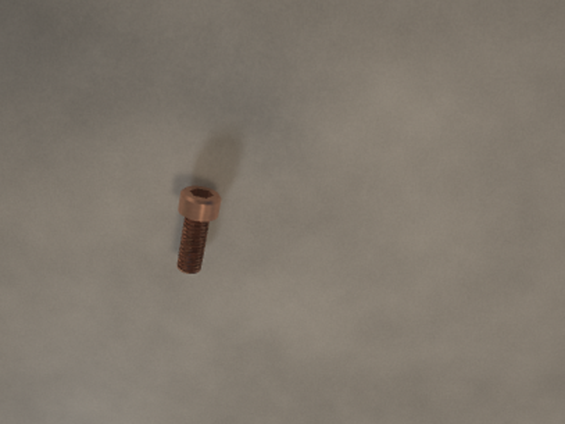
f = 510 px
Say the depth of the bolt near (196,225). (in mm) ~189 mm
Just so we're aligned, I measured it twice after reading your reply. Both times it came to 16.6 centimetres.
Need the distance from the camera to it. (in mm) 166 mm
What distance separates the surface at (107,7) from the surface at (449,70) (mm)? ~103 mm
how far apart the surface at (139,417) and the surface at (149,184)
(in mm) ~108 mm
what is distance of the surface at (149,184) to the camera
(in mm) ~171 mm
